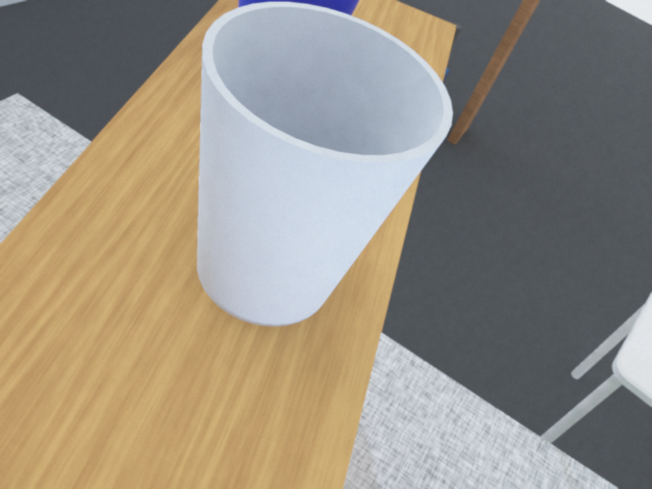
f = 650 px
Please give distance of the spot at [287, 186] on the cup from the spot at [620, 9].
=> 4.783 metres.
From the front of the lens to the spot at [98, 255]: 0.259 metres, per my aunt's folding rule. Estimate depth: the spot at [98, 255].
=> 0.259 metres.
